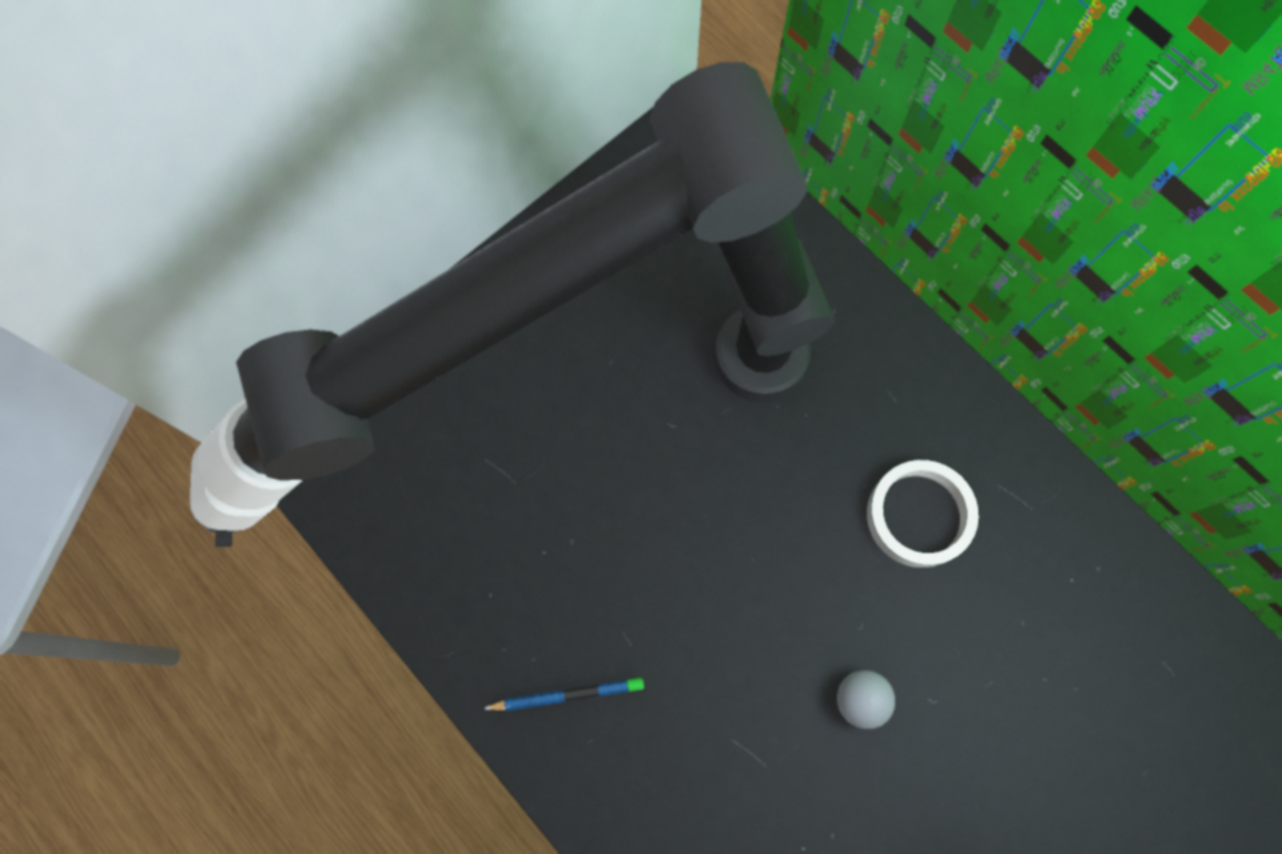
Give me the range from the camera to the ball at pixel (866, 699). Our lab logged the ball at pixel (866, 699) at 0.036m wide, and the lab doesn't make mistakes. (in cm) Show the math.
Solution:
Physical size ≈ 3.6 cm (from the question)
Opposite edges: (837, 699), (894, 699)
Size in the image = 894 - 837 = 57 px
Focal length ≈ 1000 px
Distance = focal length * physical size / size in the image = 1000 * 3.6 / 57 = 63.2 cm
